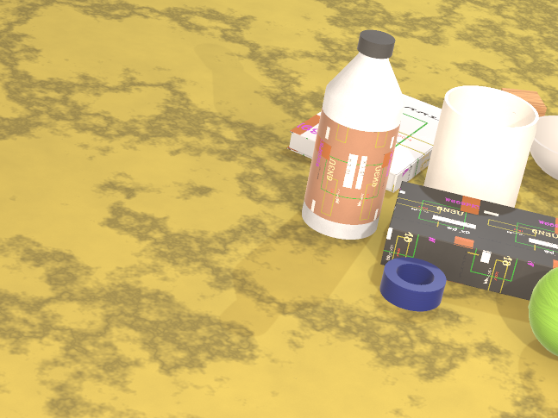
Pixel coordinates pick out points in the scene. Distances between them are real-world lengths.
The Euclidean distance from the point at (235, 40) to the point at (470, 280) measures 50.4cm.
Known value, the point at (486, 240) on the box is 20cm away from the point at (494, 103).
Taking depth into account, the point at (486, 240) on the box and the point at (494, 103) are 20cm apart.
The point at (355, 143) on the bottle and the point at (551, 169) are 30cm apart.
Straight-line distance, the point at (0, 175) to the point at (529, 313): 49.8cm.
